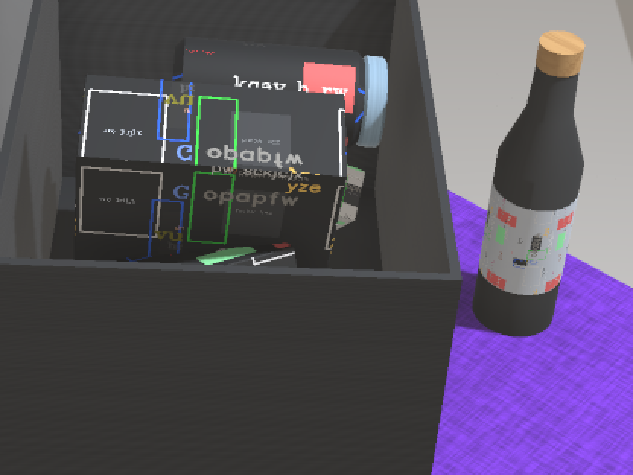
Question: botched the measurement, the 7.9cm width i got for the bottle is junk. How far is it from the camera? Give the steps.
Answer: Real size ≈ 5.8 cm
Edge pixels: (493, 175), (576, 192)
Size in the image = sqrt((576 - 493)^2 + (192 - 175)^2) = 85 px
Focal length ≈ 1630 px
Depth = focal length * real size / size in the image = 1630 * 5.8 / 85 = 111.2 cm
